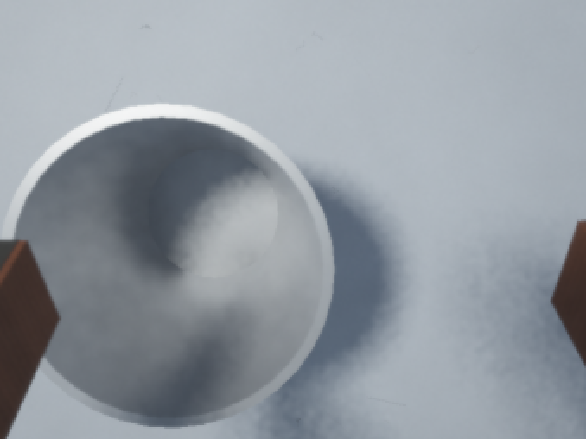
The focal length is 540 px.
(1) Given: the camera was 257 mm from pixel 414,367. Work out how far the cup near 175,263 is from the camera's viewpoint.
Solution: 242 mm
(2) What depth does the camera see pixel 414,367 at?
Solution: 257 mm
